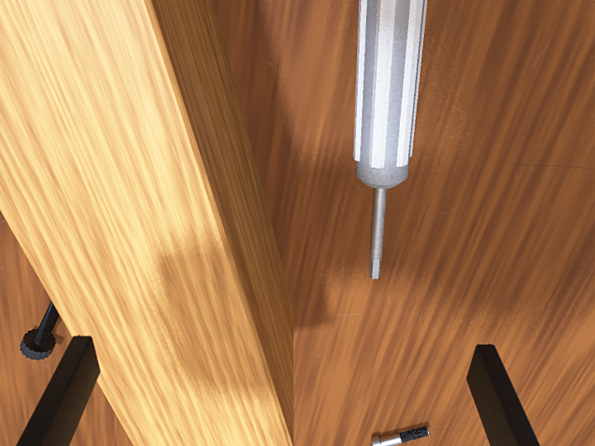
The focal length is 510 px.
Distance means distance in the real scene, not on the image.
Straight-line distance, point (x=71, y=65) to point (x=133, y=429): 11.5 centimetres.
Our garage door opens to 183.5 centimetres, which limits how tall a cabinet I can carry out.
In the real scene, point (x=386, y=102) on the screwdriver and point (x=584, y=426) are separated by 23.3 centimetres, point to point.
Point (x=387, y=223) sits 21.6 centimetres from the camera.
